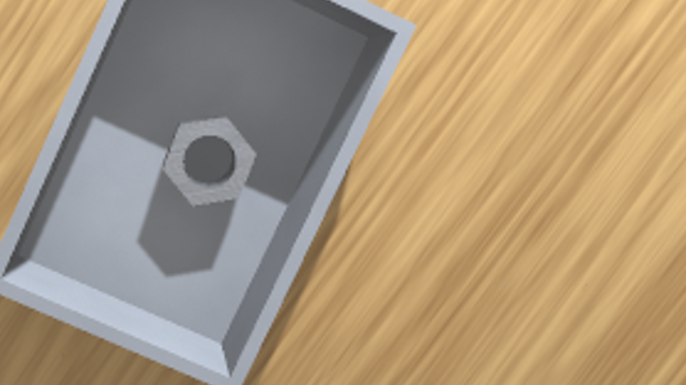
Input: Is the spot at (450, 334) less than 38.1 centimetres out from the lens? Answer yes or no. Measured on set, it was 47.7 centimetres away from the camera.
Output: No.
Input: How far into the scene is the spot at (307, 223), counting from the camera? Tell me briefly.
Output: Measured from the camera, the spot at (307, 223) is 39.5 centimetres away.
